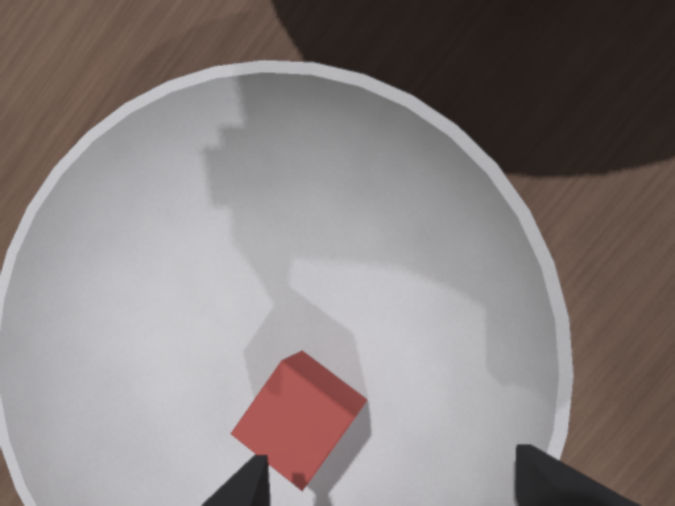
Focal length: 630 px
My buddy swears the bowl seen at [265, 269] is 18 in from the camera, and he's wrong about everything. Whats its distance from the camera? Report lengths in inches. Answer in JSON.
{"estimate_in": 7.3}

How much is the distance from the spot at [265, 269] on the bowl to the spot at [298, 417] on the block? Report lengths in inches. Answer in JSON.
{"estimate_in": 1.8}

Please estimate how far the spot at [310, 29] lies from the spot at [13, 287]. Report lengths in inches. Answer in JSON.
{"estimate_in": 4.4}

